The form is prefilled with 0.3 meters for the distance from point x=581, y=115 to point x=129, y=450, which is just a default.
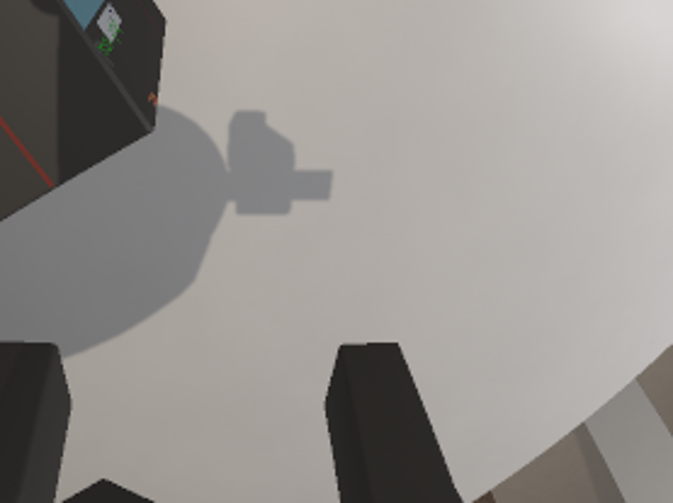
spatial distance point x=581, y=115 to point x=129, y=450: 0.27 meters.
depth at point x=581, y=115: 0.224 meters.
